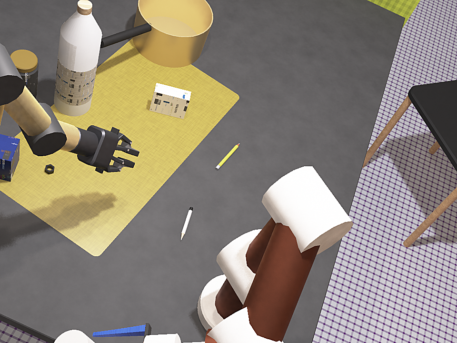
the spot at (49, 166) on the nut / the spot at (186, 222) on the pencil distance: 1.1 ft
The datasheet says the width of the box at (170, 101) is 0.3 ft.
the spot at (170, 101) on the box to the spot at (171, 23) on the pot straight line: 1.2 ft
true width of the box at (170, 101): 0.3 ft
